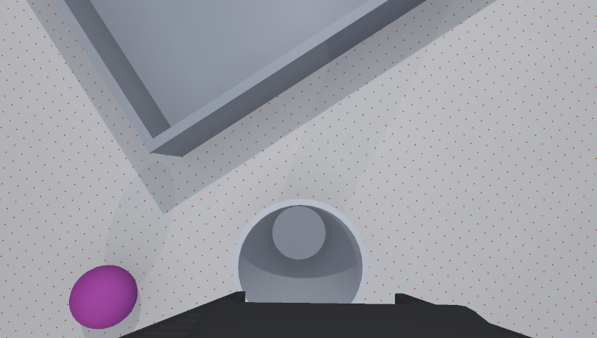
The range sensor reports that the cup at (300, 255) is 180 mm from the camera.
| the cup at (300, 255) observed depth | 180 mm |
